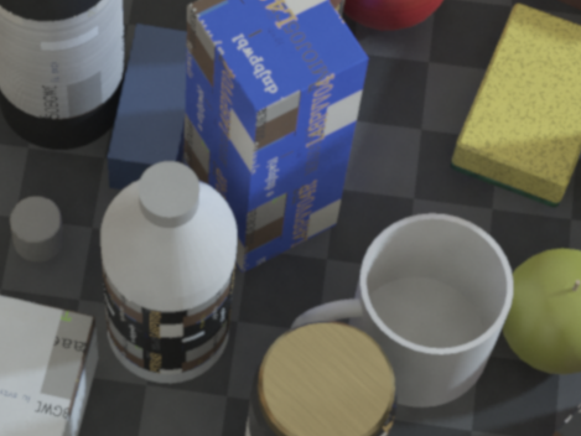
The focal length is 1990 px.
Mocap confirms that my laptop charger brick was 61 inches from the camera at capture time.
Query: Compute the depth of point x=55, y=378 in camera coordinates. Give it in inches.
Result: It's roughly 41.3 inches from the lens.
